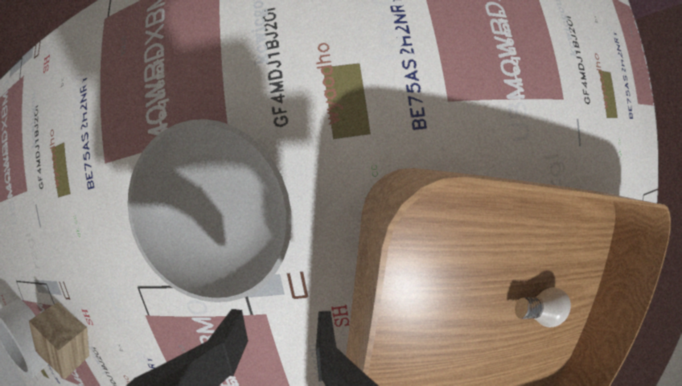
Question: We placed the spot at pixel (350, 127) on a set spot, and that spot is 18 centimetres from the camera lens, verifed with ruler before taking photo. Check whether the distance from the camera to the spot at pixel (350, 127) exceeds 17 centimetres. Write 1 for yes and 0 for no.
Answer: 1

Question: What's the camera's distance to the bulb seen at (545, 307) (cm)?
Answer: 17

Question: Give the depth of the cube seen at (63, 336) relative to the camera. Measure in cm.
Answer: 16

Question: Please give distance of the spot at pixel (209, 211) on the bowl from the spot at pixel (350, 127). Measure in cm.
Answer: 11

